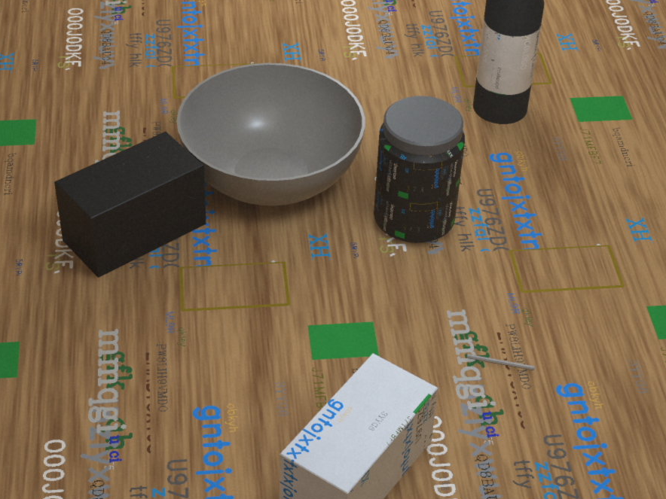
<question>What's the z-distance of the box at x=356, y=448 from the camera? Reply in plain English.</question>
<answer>The box at x=356, y=448 has a depth from the camera of 1093 mm.</answer>
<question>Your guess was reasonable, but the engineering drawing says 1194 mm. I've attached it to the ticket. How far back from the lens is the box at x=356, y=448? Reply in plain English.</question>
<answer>The camera sees the box at x=356, y=448 at a depth of 1194 mm.</answer>
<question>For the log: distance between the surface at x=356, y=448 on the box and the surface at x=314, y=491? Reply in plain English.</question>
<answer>In the real scene, the surface at x=356, y=448 on the box and the surface at x=314, y=491 are separated by 51 mm, point to point.</answer>
